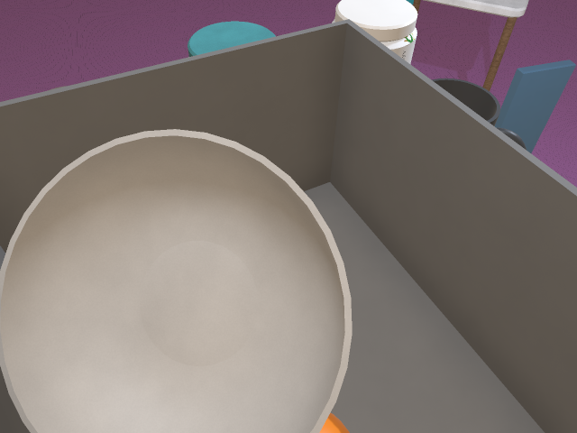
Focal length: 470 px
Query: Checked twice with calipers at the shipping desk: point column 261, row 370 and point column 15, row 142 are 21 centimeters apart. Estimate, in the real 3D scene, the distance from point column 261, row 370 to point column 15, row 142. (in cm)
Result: The answer is 21 centimeters.
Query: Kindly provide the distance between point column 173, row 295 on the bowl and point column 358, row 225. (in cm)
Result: 22.7 centimeters
